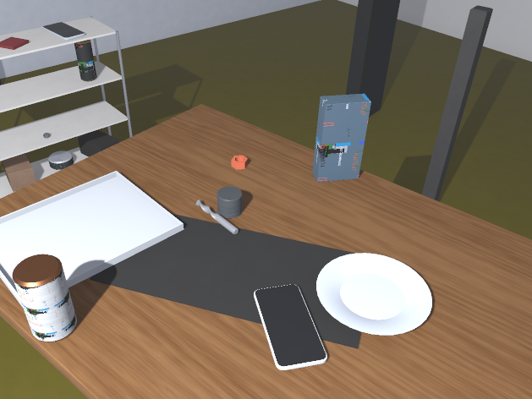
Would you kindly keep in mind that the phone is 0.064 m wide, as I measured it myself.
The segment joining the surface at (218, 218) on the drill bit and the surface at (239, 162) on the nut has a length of 0.167 m.
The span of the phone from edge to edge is 0.064 m.
